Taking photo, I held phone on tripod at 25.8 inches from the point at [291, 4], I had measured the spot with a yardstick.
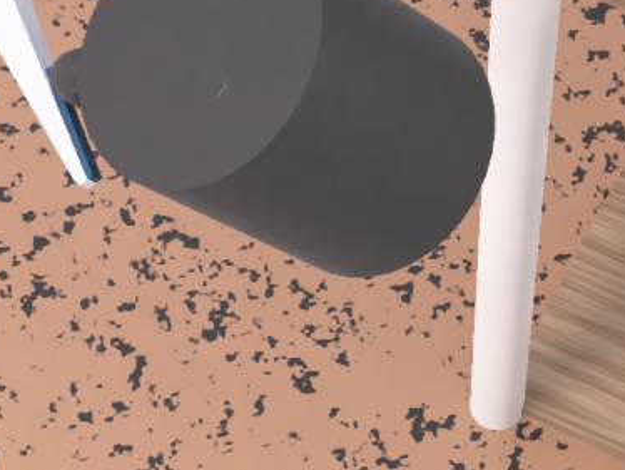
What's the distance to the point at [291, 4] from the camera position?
25.8 inches
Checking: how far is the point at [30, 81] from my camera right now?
29.5 inches
